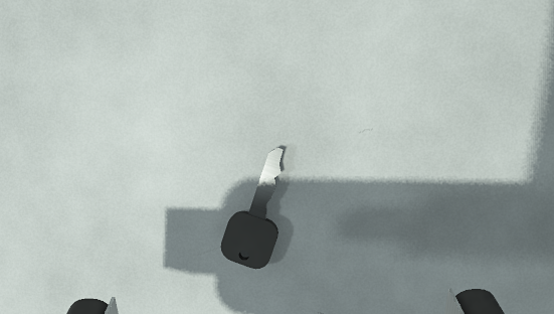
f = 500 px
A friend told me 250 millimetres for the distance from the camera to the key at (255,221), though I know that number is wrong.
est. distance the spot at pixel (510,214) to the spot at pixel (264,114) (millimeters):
94
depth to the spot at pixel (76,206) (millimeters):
194
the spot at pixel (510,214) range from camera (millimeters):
177
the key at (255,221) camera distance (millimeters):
183
